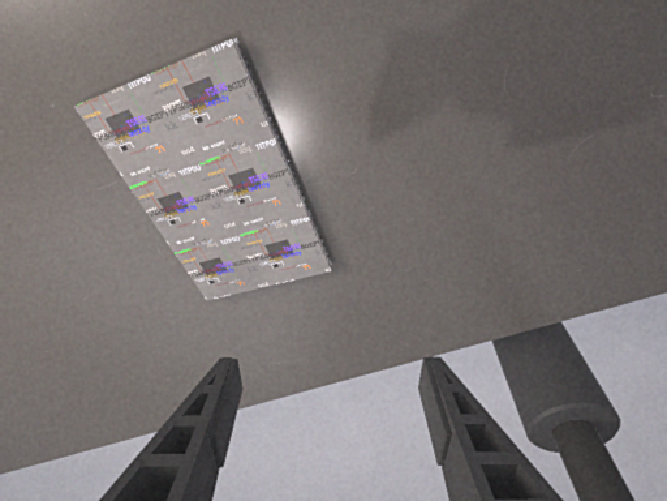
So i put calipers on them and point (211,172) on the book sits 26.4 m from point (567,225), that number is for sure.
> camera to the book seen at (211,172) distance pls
26.3 cm
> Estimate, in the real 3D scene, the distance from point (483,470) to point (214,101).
23.7 cm
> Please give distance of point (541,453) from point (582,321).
81.4 cm
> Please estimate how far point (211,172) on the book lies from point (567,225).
26.4 m can't be right. It looks like about 26.4 cm.
